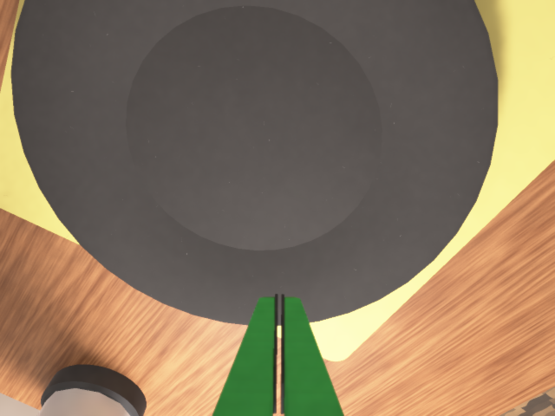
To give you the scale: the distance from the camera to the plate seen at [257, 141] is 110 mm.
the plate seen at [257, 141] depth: 110 mm
